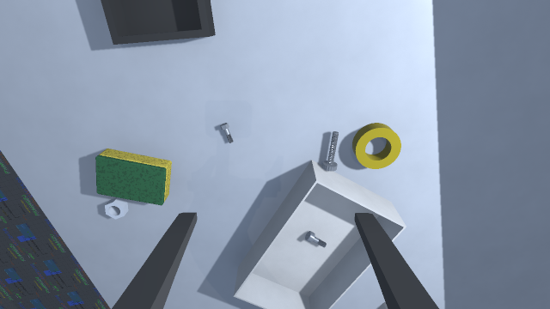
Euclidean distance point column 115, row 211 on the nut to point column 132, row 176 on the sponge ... 8.9 centimeters
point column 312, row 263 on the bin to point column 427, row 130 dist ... 26.1 centimeters
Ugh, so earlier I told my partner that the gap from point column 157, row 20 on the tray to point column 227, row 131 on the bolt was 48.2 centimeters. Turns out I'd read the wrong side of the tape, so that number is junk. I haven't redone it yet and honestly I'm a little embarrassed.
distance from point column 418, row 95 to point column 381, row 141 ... 7 centimeters
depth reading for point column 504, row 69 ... 35.1 centimeters
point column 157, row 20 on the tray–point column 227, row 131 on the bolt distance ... 14.6 centimeters
